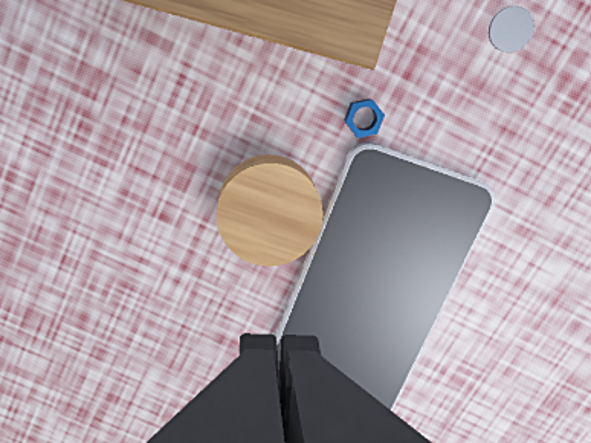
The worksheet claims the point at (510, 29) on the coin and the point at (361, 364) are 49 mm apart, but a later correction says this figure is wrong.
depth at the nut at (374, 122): 307 mm.
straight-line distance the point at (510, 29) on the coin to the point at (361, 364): 178 mm.
